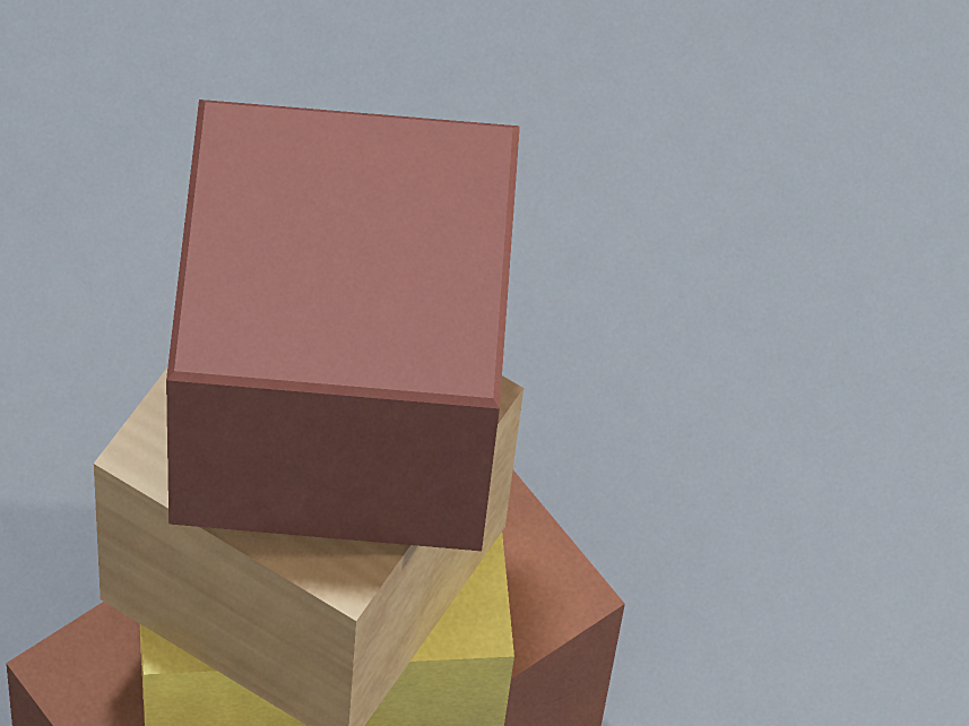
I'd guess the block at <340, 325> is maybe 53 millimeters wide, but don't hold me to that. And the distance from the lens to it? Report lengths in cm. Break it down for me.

True size ≈ 4.1 cm
Edges: (174, 311), (503, 338)
Size in pixels = √((503 - 174)² + (338 - 311)²) = 330 px
Focal length ≈ 4260 px
Depth = focal length × true size / size in pixels = 4260 × 4.1 / 330 = 52.9 cm
